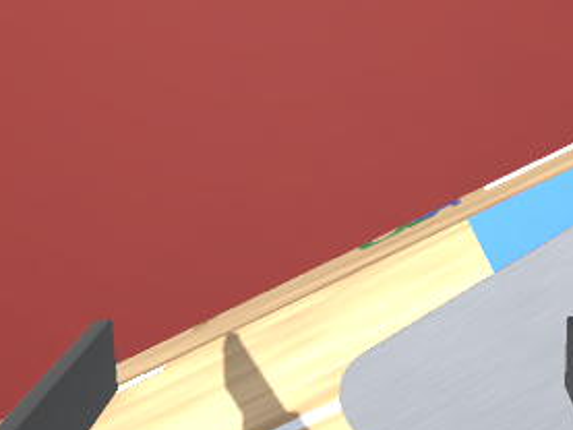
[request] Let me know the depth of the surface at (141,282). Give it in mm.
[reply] Relative to the camera, the surface at (141,282) sits at a depth of 1091 mm.
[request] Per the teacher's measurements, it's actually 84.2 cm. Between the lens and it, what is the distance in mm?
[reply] Along the camera's viewing axis, the surface at (141,282) is 842 mm out.
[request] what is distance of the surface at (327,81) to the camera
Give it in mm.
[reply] The depth at the surface at (327,81) is 775 mm.
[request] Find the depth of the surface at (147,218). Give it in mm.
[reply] The camera is separated from the surface at (147,218) by 826 mm.
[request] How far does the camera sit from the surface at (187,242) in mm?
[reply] The surface at (187,242) sits 827 mm from the camera.
